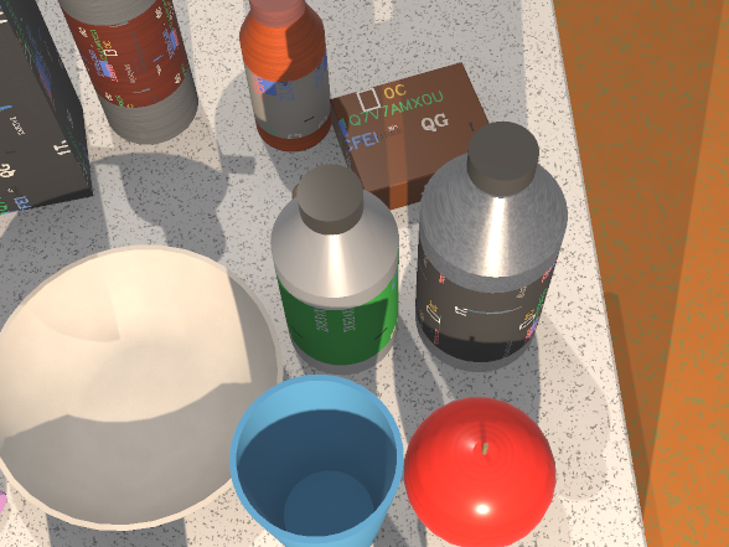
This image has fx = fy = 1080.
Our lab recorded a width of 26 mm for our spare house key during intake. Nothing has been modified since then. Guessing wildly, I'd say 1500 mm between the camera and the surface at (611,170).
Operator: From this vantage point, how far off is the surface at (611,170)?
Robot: 1754 mm
